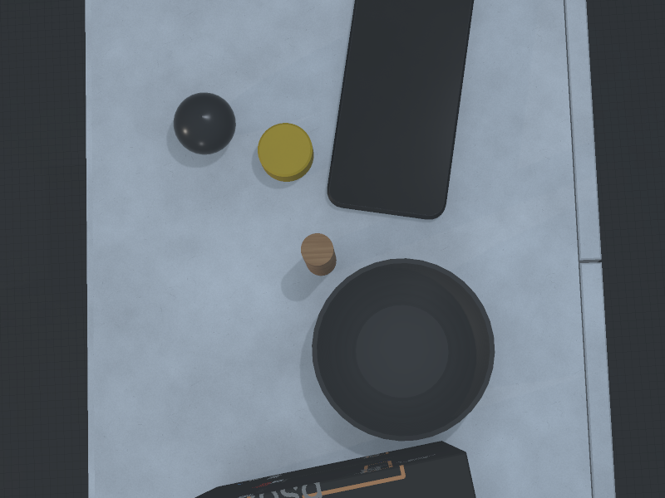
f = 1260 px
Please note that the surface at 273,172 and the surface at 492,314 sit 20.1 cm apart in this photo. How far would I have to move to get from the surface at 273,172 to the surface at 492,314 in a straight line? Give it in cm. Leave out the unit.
20.1
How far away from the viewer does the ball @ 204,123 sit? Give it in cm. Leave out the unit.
94.9
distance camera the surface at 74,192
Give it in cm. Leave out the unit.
258.7
